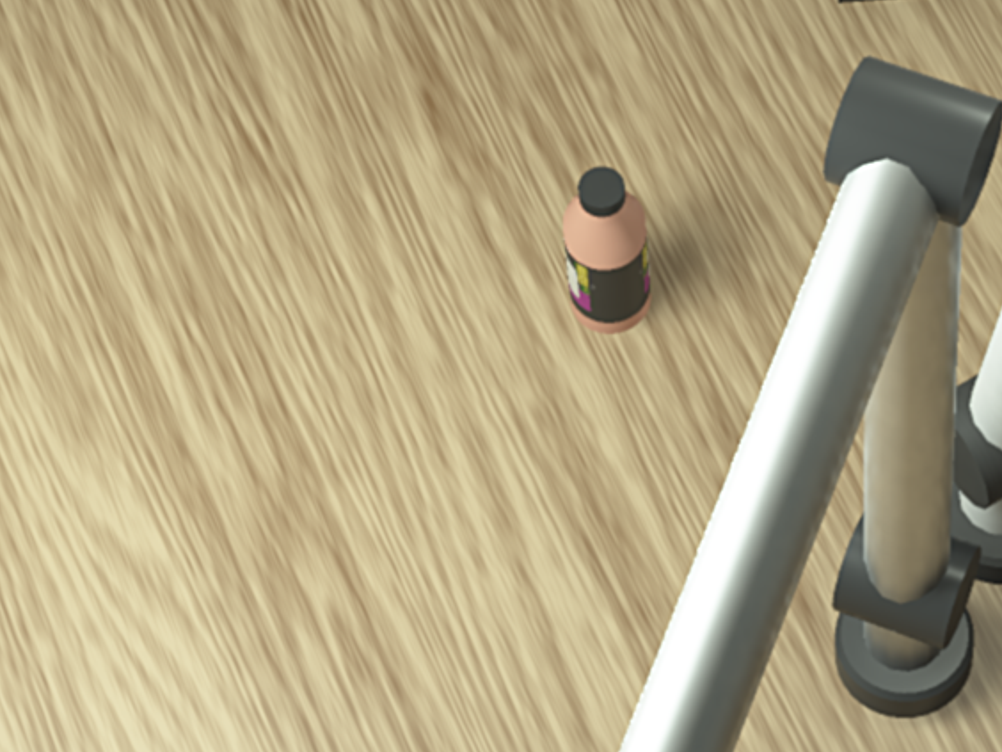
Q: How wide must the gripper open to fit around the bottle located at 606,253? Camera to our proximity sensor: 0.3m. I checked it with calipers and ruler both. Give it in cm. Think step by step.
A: Distance from the camera: about 286.7 cm
Endpoints: (565, 253), (646, 247)
Span in pixels = sqrt((646 - 565)^2 + (253 - 247)^2) = 81 px
Focal length: about 4500 px
Physical span = distance from the camera * span in pixels / focal length = 286.7 * 81 / 4500 = 5.2 cm
